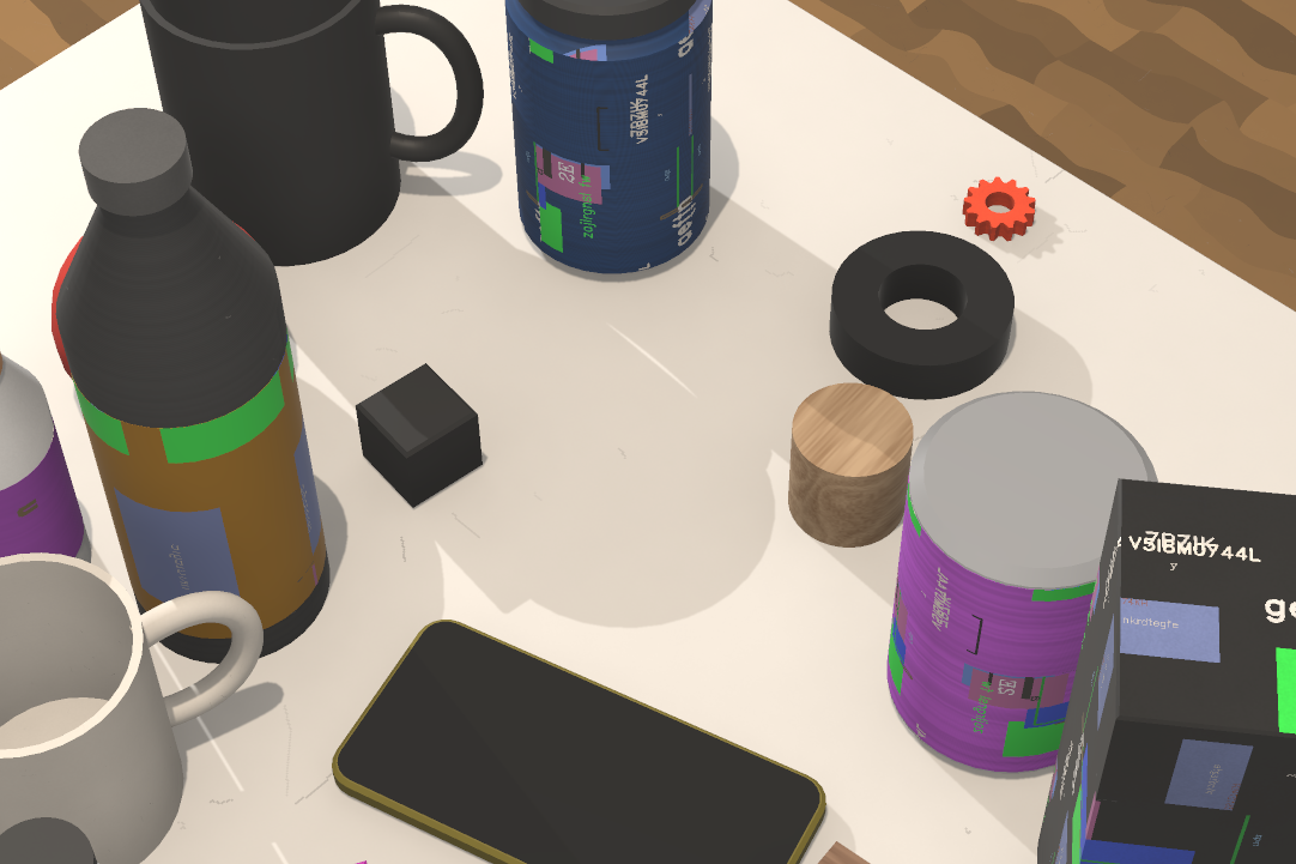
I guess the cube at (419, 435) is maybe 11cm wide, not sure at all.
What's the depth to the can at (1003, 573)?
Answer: I'd say 72.8cm.
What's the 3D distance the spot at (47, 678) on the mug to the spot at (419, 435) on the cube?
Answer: approx 14.9cm
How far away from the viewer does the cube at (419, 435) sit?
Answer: Maybe 86.6cm.
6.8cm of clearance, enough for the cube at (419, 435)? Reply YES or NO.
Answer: YES
